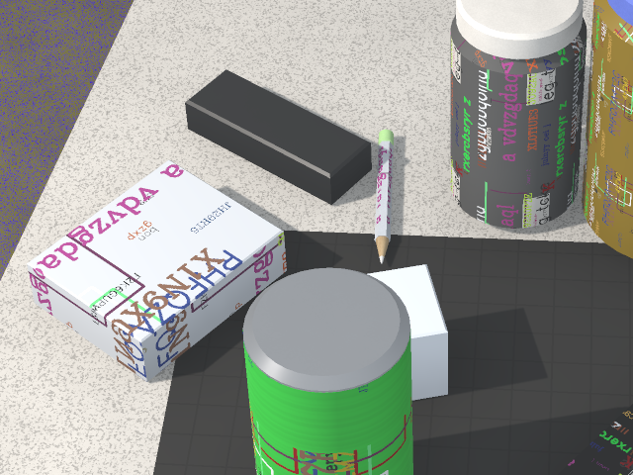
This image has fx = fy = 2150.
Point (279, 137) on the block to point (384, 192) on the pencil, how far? 6 centimeters
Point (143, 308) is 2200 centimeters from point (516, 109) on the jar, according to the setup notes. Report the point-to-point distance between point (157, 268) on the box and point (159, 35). 20.9 centimeters
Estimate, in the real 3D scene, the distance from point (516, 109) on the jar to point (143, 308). That 2200 centimeters doesn't fit this picture. I'd estimate 19.4 centimeters.
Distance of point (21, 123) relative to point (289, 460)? 125.1 centimeters
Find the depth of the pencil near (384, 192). 106 centimeters
